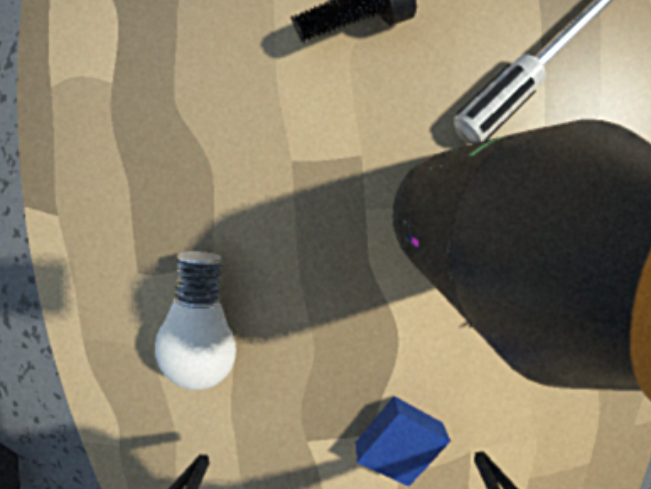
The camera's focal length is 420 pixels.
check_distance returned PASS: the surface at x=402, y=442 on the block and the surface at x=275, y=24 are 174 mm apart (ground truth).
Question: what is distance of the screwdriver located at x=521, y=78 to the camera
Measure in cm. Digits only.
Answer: 13.5

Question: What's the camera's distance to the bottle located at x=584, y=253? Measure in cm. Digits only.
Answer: 4.6

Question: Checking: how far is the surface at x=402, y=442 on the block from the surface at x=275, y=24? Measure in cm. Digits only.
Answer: 17.4

